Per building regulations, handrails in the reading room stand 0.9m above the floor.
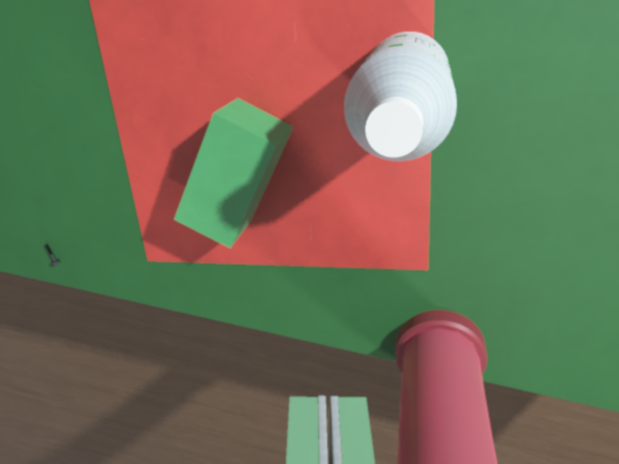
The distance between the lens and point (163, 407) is 1.546m.
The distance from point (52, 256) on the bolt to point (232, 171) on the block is 0.283m.
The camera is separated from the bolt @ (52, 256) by 0.599m.
